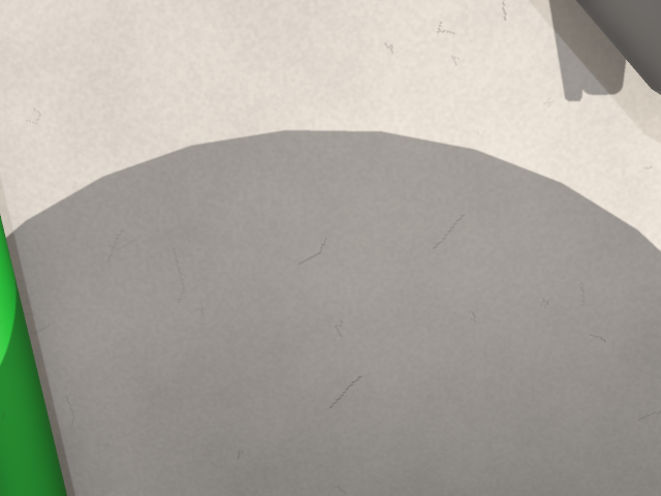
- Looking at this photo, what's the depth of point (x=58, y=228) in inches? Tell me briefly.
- Point (x=58, y=228) has a depth from the camera of 4.6 in.
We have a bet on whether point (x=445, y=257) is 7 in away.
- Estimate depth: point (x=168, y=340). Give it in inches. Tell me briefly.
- In camera coordinates, point (x=168, y=340) has a depth of 4.8 in.
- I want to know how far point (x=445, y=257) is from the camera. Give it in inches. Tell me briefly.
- The camera is separated from point (x=445, y=257) by 4.7 in.
